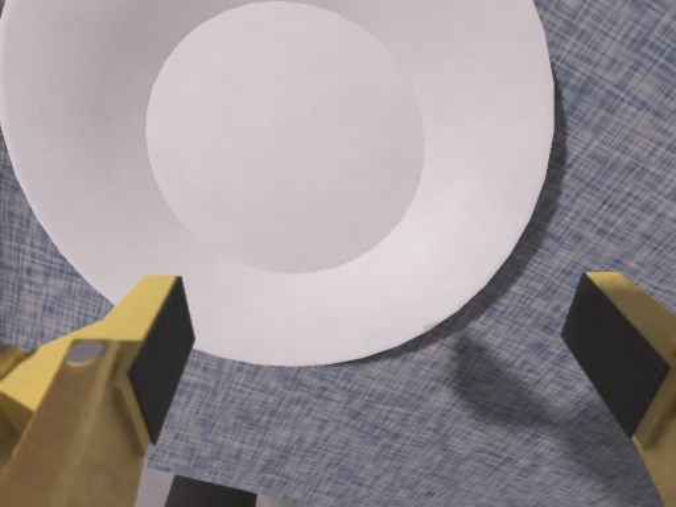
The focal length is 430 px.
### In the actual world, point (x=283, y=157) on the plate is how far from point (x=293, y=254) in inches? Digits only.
1.9

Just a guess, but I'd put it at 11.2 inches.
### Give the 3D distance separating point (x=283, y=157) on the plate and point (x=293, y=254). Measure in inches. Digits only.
1.9

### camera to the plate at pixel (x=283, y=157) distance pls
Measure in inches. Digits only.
7.1

